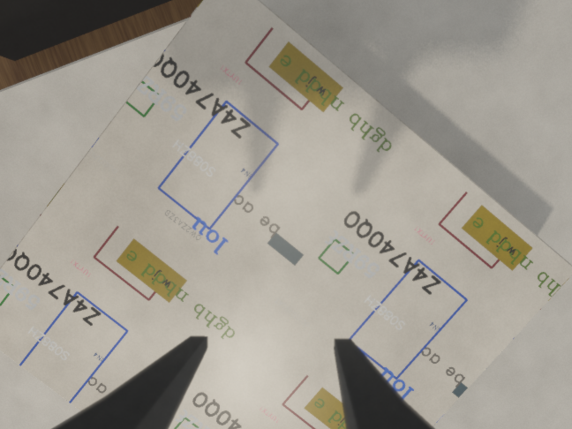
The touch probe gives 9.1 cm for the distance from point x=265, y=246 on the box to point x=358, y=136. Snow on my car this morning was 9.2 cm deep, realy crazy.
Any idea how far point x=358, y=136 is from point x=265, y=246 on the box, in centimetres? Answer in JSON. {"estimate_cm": 9.1}
